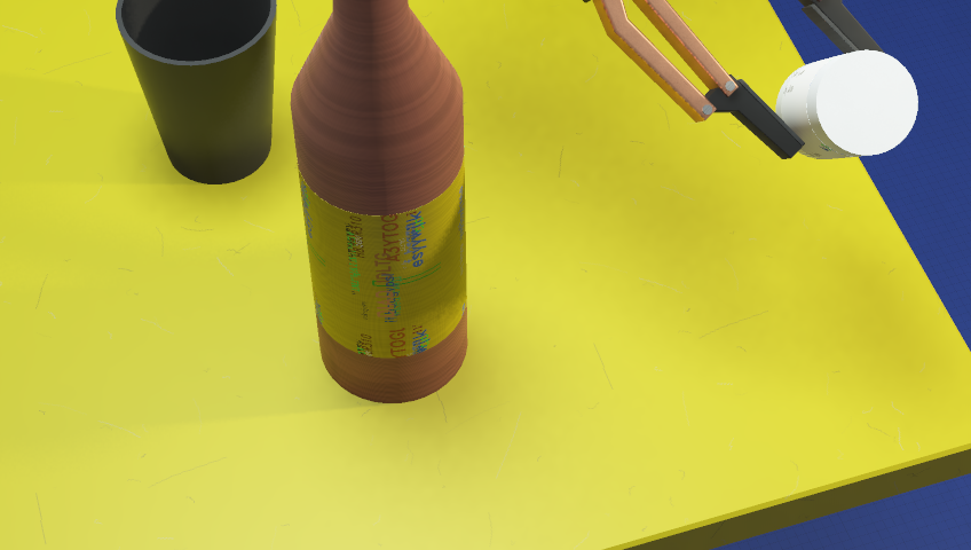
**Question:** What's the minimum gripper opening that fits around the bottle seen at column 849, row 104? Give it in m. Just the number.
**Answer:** 0.045

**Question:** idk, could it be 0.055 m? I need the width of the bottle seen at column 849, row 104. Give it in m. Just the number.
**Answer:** 0.045

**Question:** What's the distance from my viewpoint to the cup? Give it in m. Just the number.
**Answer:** 1.009

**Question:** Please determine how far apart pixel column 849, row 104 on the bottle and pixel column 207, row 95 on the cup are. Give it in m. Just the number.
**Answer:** 0.335

